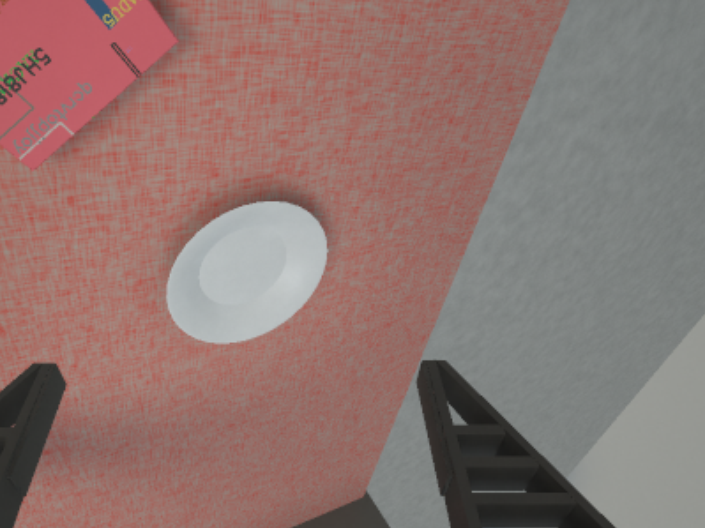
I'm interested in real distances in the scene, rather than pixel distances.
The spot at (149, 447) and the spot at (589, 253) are 103.4 inches apart.
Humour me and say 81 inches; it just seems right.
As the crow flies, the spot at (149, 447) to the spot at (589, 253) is 103.4 inches.
